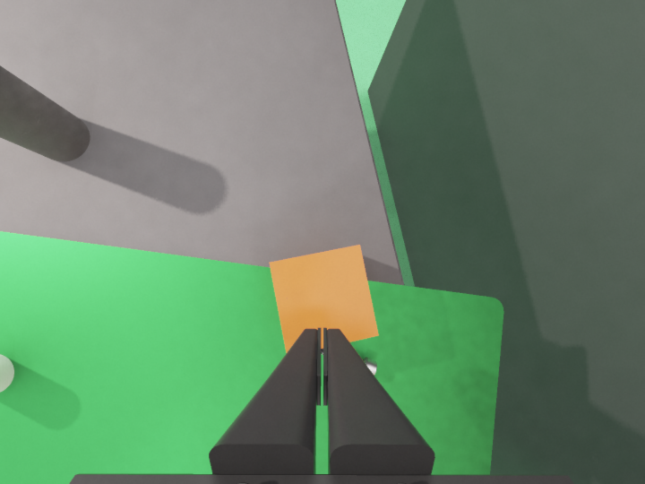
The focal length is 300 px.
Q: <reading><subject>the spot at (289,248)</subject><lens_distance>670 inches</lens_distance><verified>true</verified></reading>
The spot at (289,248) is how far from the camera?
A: I think there's been a mix-up: it looks like 8.1 inches, not 670 inches.
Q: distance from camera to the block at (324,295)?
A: 6.1 inches
